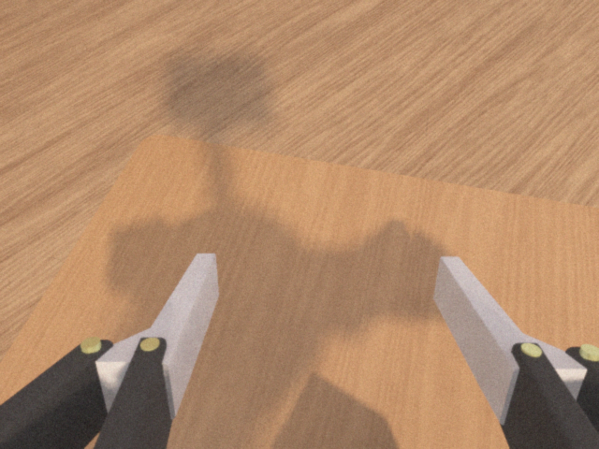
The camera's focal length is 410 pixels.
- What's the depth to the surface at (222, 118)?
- Depth: 259mm.
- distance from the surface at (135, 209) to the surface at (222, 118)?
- My estimate is 79mm.
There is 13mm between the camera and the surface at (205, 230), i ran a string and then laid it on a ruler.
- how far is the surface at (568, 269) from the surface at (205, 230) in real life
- It's about 176mm.
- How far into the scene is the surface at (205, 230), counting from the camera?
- About 217mm, going by the photo. Is 13mm a typo?
